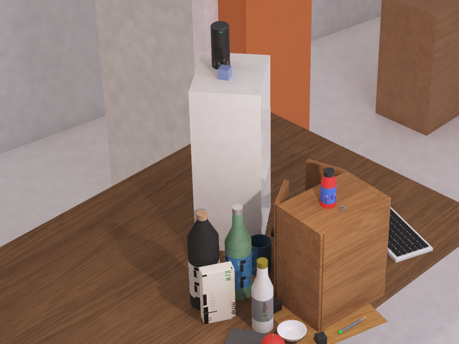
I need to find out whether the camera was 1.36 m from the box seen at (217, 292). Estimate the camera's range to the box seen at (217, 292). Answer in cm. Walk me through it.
Actual size ≈ 9.9 cm
Edges: (199, 293), (234, 291)
Size in the image = √((234 − 199)² + (293 − 291)²) = 35 px
Focal length ≈ 1190 px
Depth = focal length × actual size ÷ size in the image = 1190 × 9.9 ÷ 35 = 336.6 cm
